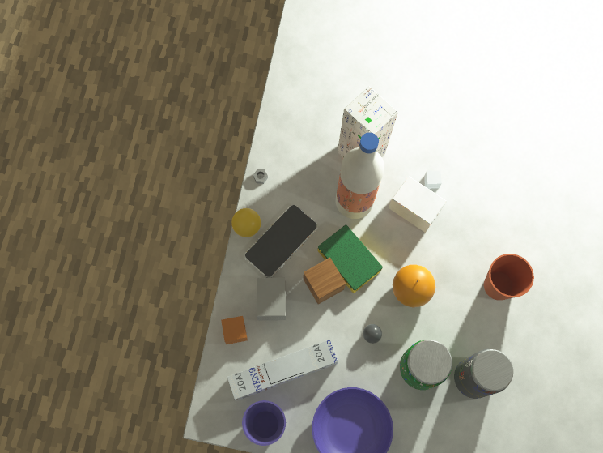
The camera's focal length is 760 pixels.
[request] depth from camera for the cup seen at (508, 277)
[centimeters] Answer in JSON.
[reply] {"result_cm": 147}
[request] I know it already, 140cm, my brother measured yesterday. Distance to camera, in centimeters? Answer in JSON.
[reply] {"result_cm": 140}
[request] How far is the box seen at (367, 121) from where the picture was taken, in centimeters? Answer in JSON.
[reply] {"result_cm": 128}
